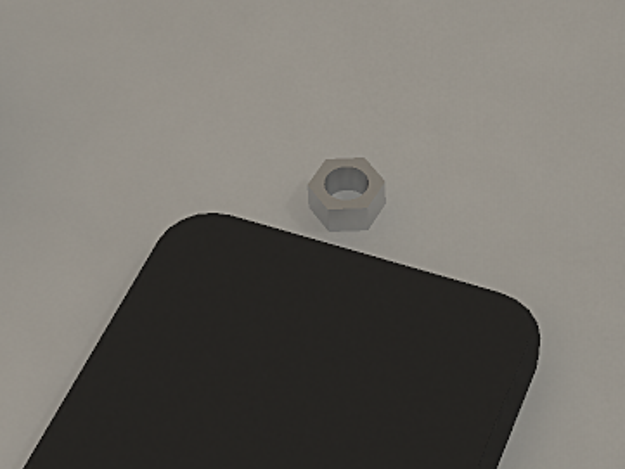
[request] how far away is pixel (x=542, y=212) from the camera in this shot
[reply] 0.341 meters
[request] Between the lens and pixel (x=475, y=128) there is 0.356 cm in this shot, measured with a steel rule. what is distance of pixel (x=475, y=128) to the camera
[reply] Roughly 0.356 meters. The 0.356 cm figure must have the wrong number or unit.
